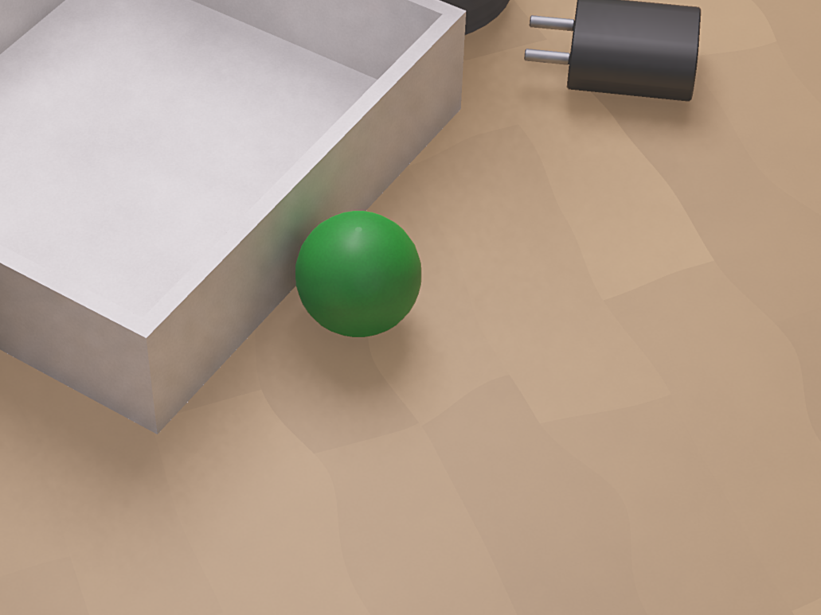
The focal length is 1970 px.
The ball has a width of 39 mm.
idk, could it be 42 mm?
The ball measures 39 mm across.
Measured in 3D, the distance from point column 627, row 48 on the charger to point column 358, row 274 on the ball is 154 mm.
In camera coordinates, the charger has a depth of 689 mm.
